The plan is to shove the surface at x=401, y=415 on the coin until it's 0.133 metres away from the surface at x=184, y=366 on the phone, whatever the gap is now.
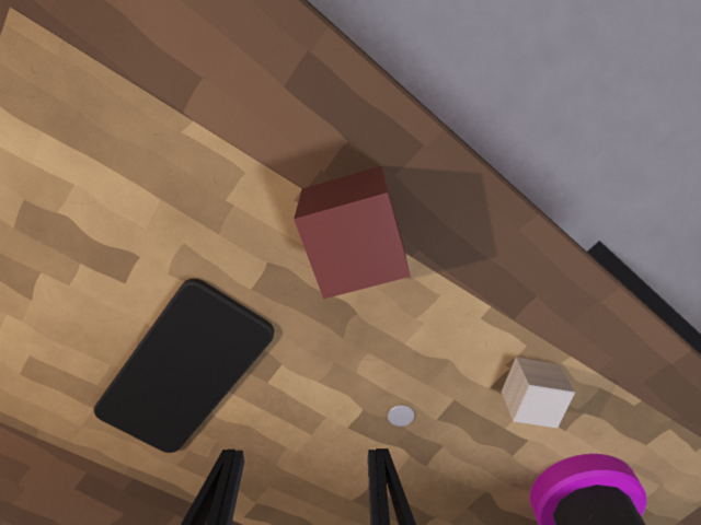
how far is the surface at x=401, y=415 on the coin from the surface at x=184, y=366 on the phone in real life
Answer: Around 0.168 metres.
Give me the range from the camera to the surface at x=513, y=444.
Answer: Around 0.418 metres.
